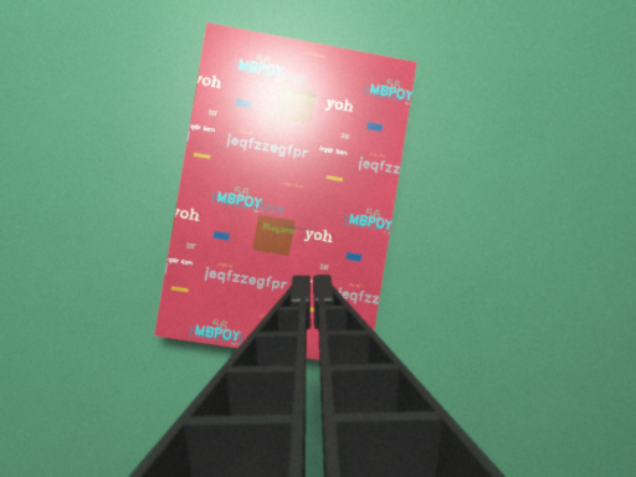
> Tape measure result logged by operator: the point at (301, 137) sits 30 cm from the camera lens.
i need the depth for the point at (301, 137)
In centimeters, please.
30 cm.
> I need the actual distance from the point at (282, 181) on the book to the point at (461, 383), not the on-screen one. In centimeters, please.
22.2 cm.
